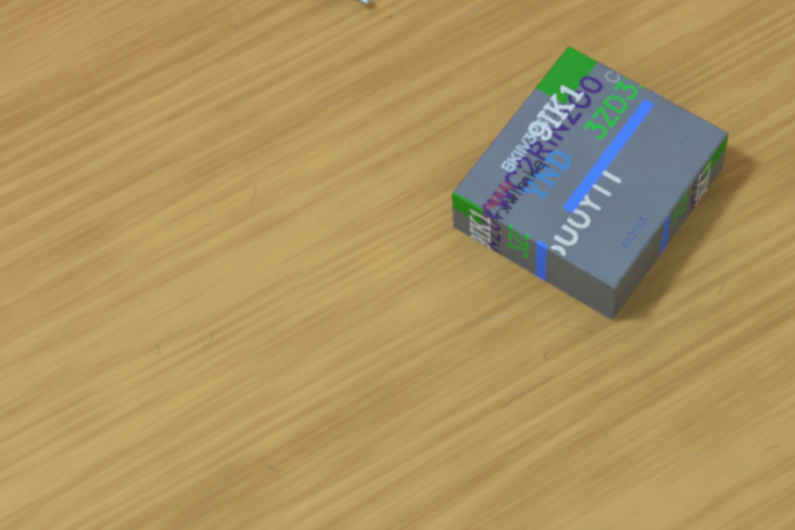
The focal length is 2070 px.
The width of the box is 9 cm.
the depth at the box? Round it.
The camera is 92 cm from the box.
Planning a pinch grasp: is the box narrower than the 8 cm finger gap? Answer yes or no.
No.
